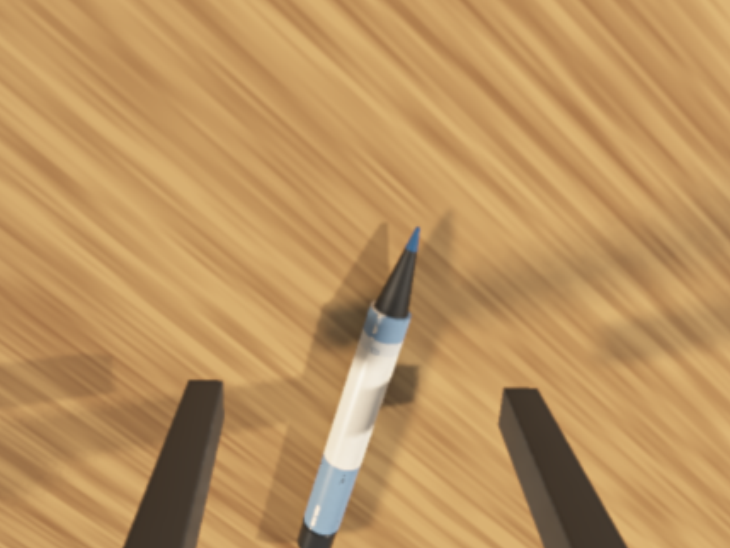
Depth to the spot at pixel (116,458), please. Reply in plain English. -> Somewhere near 16.9 centimetres.
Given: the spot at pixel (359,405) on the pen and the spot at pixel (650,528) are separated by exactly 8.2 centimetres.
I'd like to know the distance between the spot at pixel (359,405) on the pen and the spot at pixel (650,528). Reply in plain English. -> According to the information above, 8.2 centimetres.
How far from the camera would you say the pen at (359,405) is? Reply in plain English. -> That's 15.5 centimetres.
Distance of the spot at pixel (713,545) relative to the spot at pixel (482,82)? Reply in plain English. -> It comes to 12.9 centimetres.
